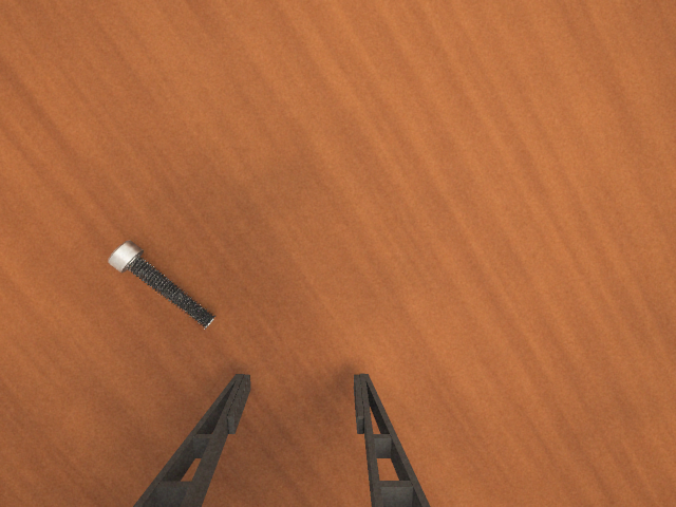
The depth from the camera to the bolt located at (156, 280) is 5.1 inches.
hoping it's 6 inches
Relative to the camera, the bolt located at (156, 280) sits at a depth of 5.1 inches.
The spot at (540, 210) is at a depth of 5.2 inches.
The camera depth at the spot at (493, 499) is 6.2 inches.
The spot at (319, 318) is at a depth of 5.5 inches.
